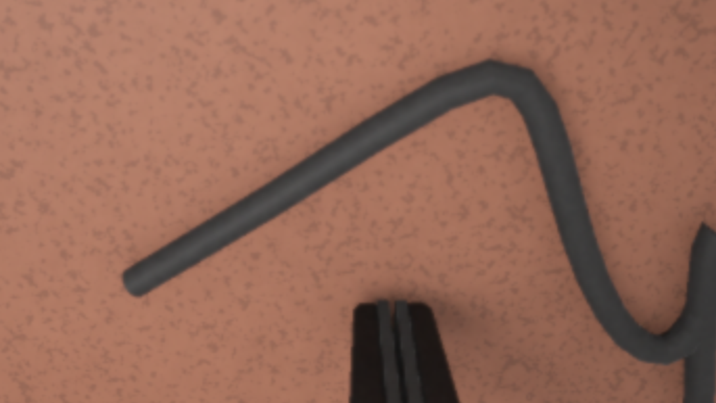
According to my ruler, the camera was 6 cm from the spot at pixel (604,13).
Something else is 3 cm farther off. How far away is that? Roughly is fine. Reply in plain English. Going by the figure you gave, it's 9 cm.
